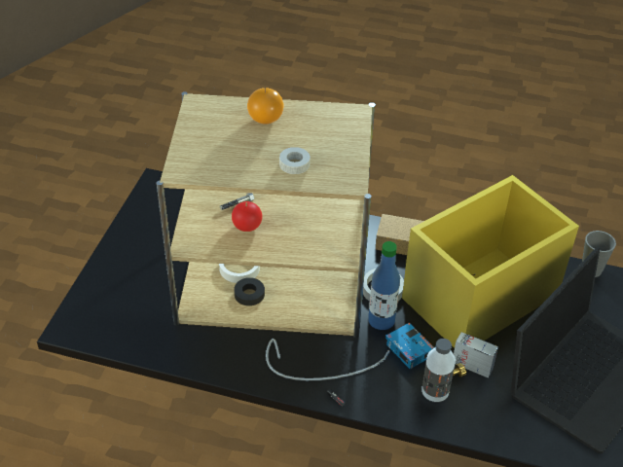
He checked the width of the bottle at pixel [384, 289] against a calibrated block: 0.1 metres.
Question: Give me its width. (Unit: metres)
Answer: 0.1 metres

